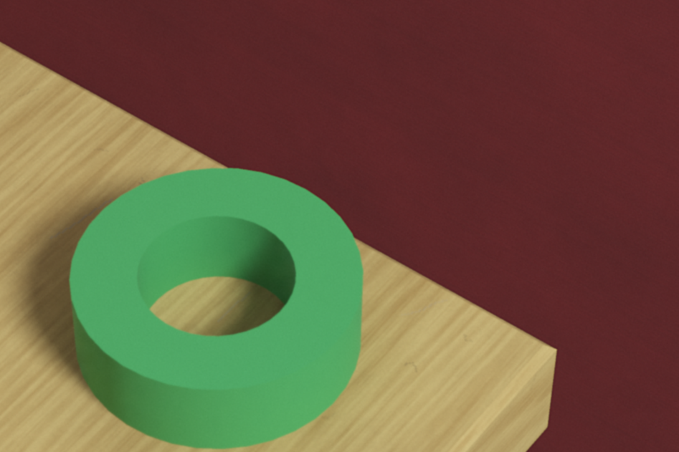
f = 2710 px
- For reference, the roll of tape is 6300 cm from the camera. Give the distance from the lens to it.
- 6300 cm can't be right. It looks like about 53 cm.
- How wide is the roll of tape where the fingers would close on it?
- About 6 cm across.
